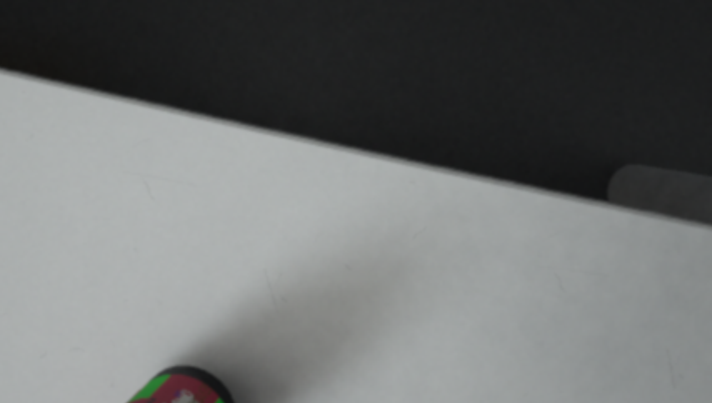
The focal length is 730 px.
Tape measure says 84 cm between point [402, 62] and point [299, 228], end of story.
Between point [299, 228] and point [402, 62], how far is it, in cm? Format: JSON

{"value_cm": 84}

